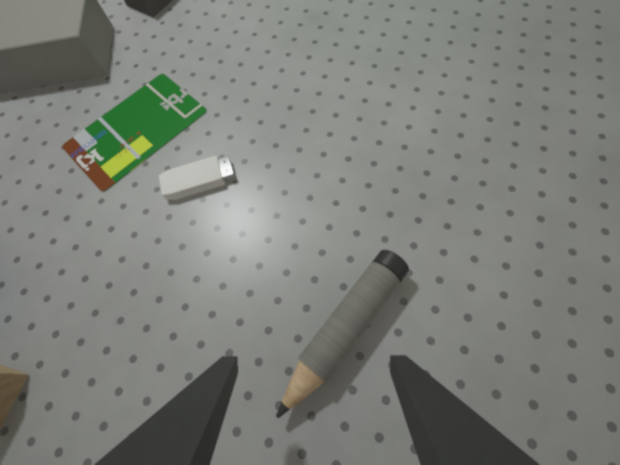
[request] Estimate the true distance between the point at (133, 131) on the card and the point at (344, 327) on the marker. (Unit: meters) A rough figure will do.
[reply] Around 0.19 m, point to point.
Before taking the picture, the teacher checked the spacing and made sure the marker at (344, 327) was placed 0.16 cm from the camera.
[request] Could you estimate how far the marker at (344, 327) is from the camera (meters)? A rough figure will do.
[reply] That 0.16 cm doesn't fit this picture. I'd estimate 0.16 m.
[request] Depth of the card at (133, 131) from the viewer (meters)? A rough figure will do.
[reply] About 0.24 m.
